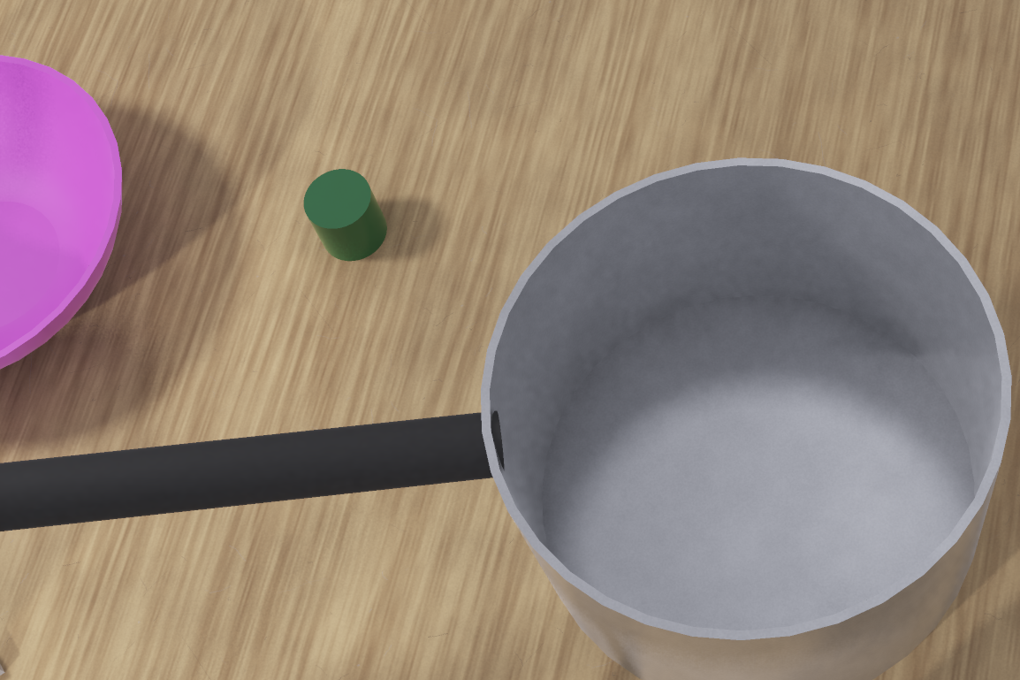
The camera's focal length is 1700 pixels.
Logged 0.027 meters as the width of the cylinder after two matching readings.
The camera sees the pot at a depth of 0.641 meters.
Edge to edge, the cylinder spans 0.027 meters.
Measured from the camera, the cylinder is 0.678 meters away.
